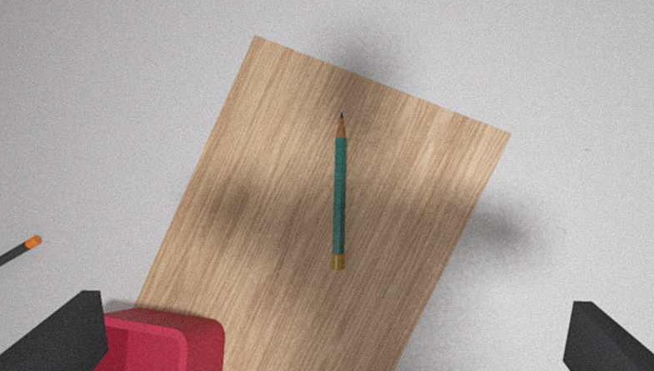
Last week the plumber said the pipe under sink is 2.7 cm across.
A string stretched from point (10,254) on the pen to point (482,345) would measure 47.6 cm.
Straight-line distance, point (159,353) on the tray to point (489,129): 33.6 cm.
